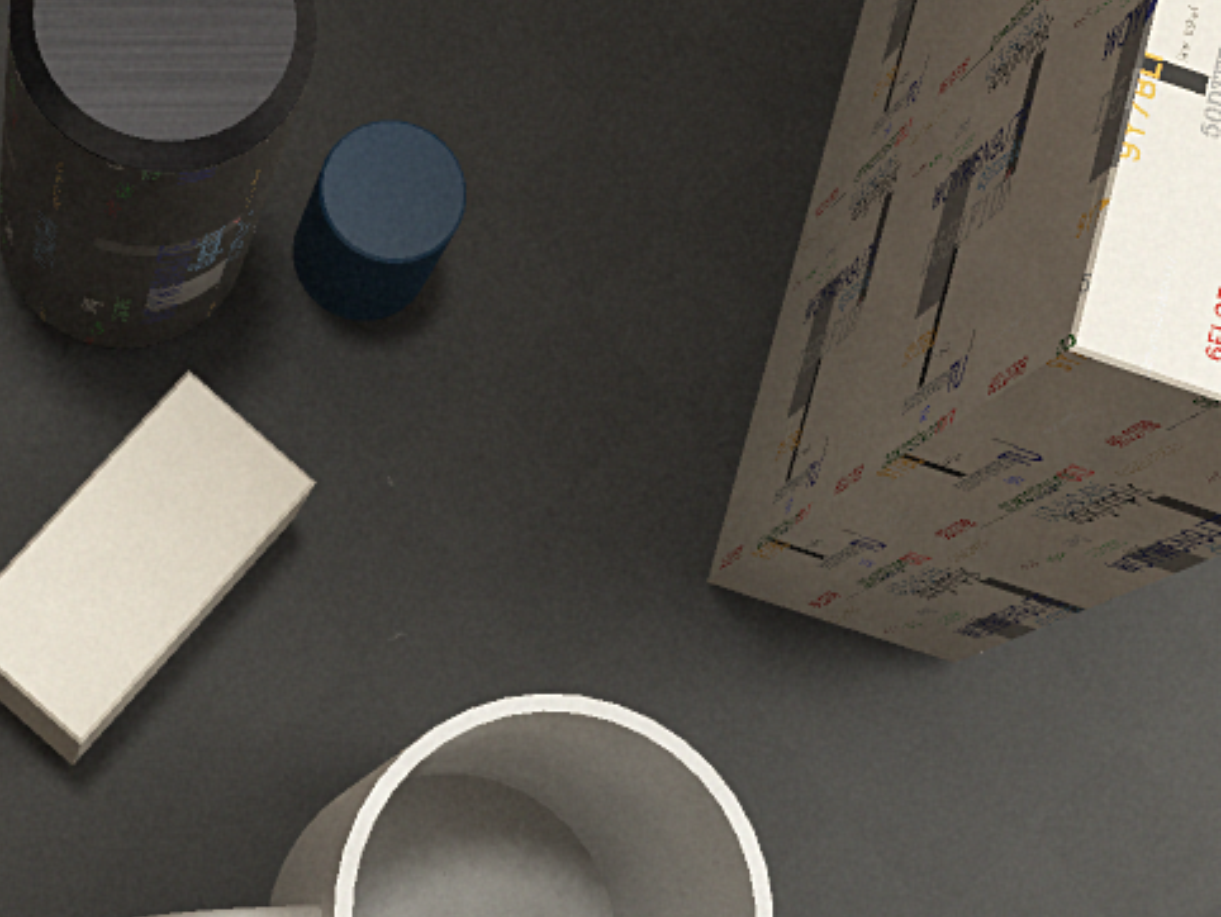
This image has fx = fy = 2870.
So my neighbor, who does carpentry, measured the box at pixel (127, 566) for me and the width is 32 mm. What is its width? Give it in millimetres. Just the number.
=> 32
